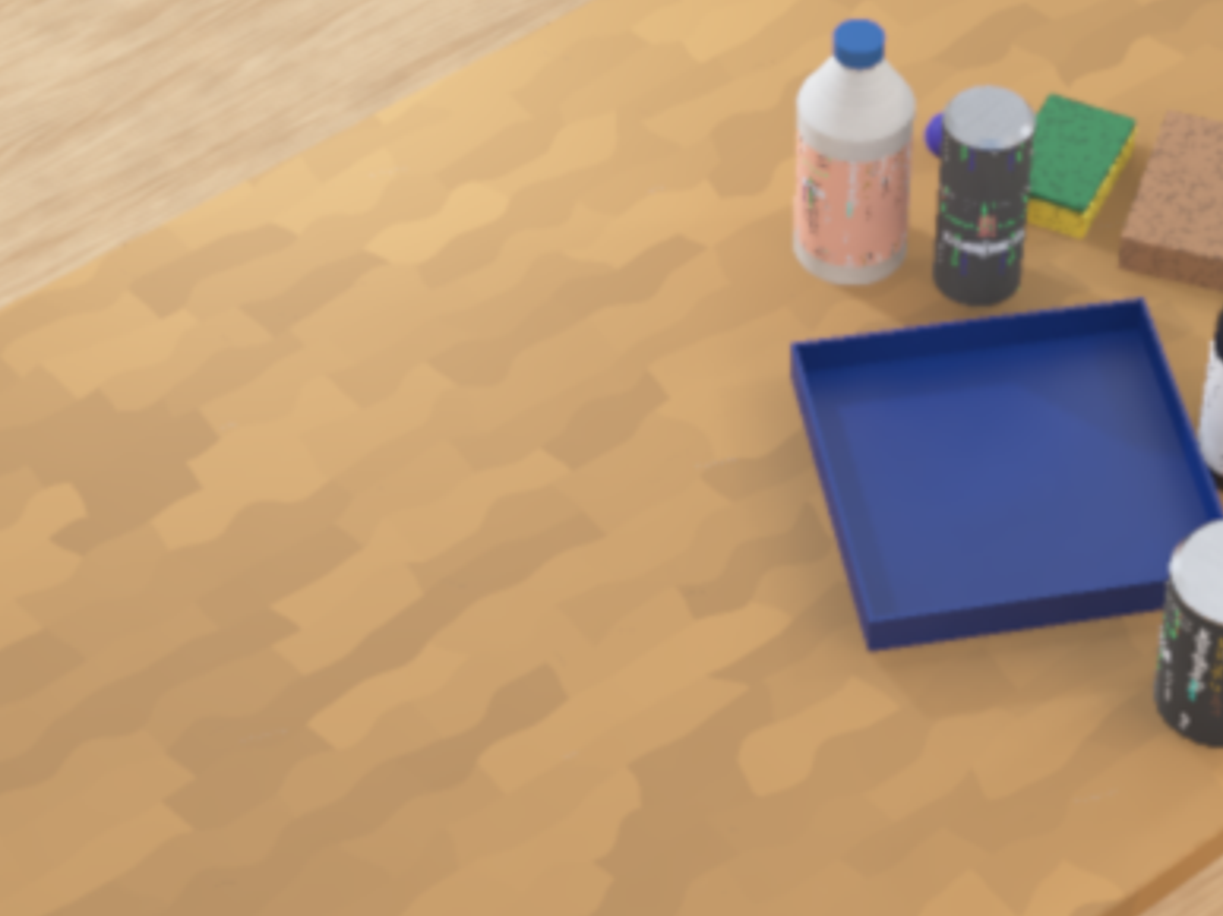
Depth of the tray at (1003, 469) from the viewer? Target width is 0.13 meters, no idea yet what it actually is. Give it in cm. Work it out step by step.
Physical span ≈ 21.6 cm
Edge pixels: (827, 497), (1196, 445)
Span in the image = √((1196 - 827)² + (497 - 445)²) = 373 px
Focal length ≈ 3750 px
Distance from the camera = focal length × physical span / span in the image = 3750 × 21.6 / 373 = 217.2 cm
